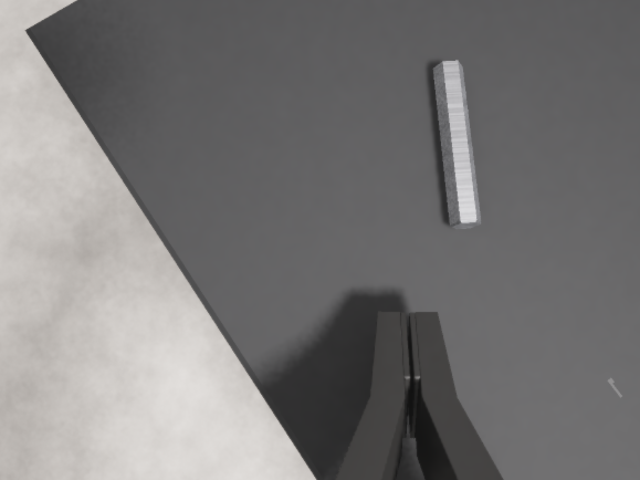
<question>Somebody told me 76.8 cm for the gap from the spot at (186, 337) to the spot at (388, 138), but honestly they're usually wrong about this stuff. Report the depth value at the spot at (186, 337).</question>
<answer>108.6 cm</answer>
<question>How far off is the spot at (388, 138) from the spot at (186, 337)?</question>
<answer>95.6 cm</answer>
